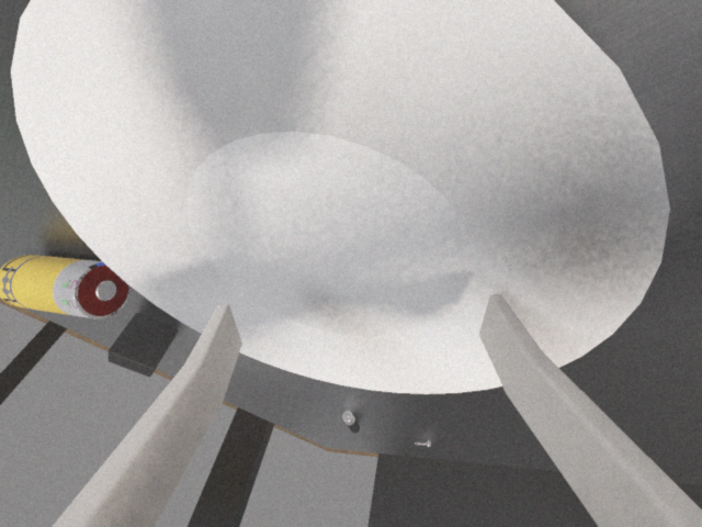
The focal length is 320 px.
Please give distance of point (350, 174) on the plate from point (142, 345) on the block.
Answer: 226mm
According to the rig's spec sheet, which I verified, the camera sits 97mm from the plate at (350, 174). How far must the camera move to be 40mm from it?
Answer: 57mm
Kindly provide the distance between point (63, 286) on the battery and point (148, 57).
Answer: 147mm
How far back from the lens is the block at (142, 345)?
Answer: 228mm
